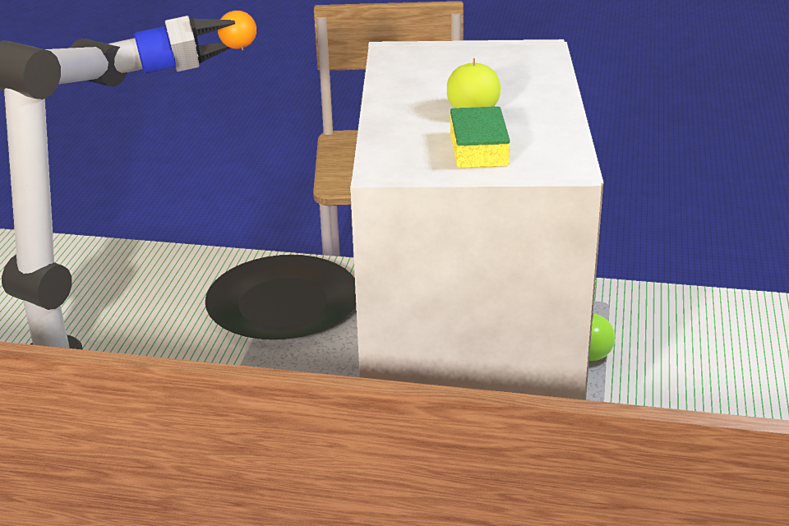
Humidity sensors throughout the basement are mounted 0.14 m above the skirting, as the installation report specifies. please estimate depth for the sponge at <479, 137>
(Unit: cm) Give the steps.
Real span ≈ 6.9 cm
Edge pixels: (451, 138), (508, 136)
Span in the image = sqrt((508 - 451)^2 + (138 - 136)^2) = 57 px
Focal length ≈ 1170 px
Distance from the camera = focal length * real span / span in the image = 1170 * 6.9 / 57 = 141.6 cm
